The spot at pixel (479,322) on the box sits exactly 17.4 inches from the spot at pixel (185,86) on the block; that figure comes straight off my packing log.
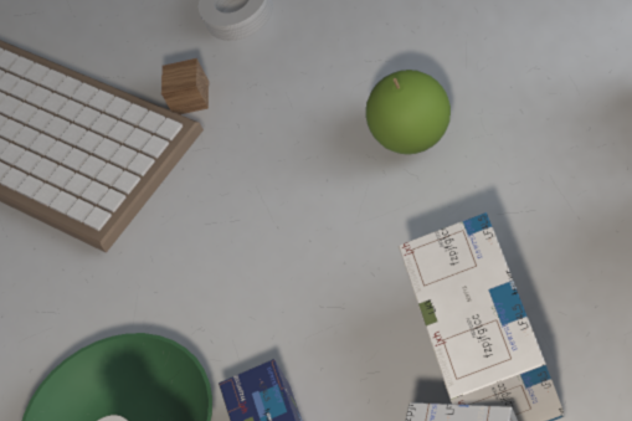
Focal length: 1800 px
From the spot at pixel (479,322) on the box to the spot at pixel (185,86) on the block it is 17.4 inches.
